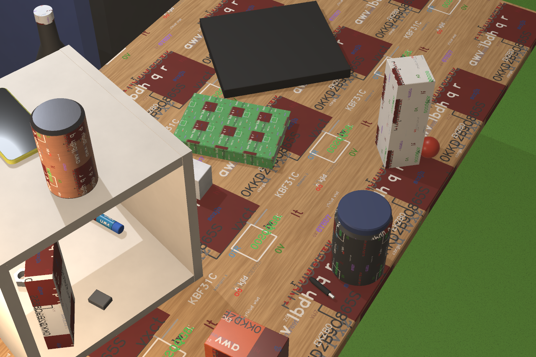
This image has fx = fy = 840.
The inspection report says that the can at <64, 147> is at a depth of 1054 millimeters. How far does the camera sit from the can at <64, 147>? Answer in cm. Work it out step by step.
Distance from the camera ~ 105.4 cm (from the question)
There's nothing to calculate: the depth is 105.4 cm.
